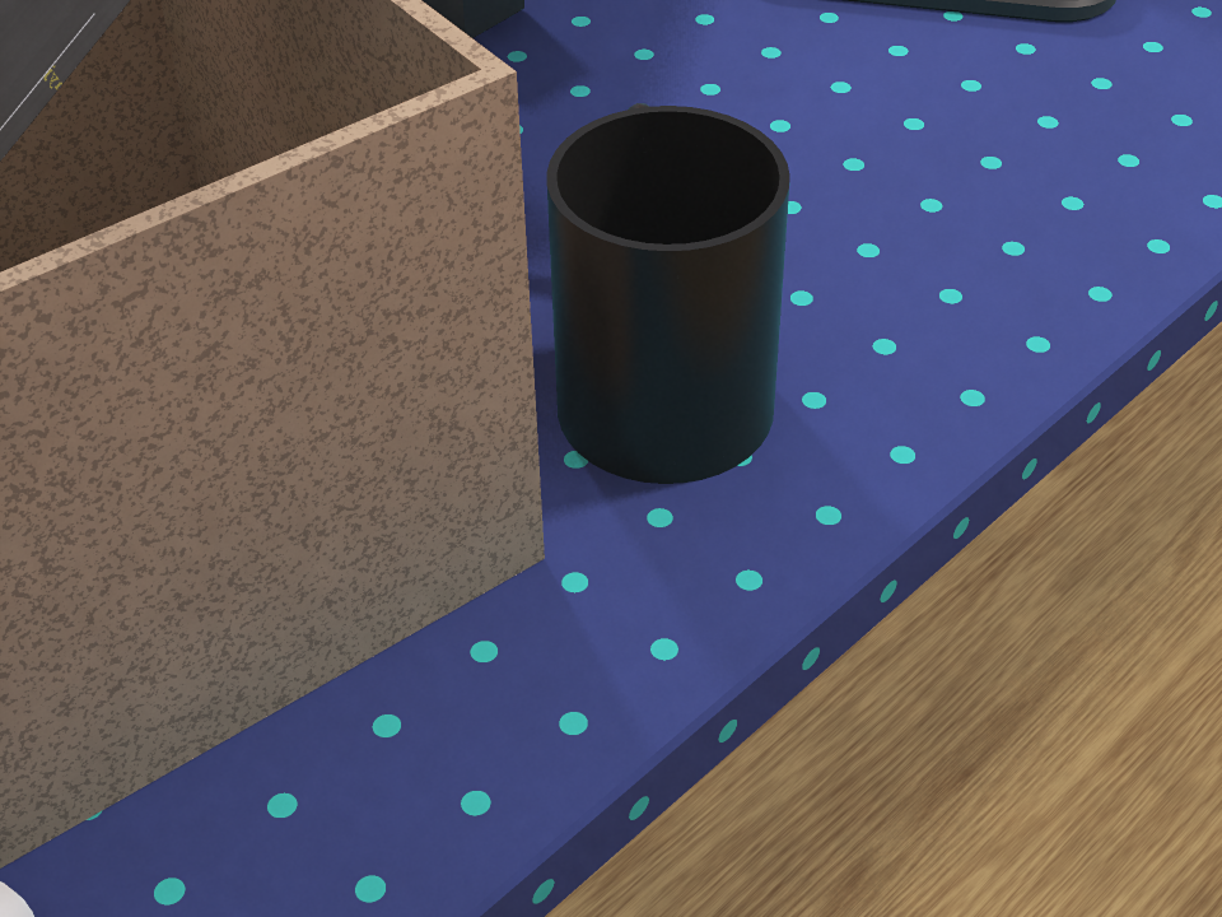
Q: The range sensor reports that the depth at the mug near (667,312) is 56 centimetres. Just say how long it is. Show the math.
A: Distance ~ 56.0 cm (as stated)
Endpoints: (647, 481), (672, 106)
Apparent span = sqrt((672 - 647)**2 + (481 - 106)**2) = 376 px
Focal length ~ 1830 px
Actual span = distance * apparent span / focal length = 56.0 * 376 / 1830 = 11.5 cm
